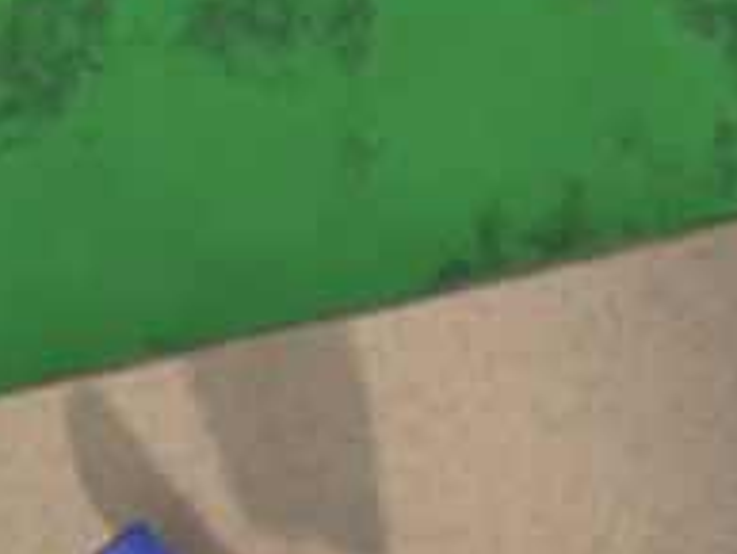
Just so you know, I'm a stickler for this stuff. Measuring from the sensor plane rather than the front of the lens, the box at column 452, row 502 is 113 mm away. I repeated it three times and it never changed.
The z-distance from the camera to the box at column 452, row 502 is 113 mm.
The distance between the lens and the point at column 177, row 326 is 136 mm.
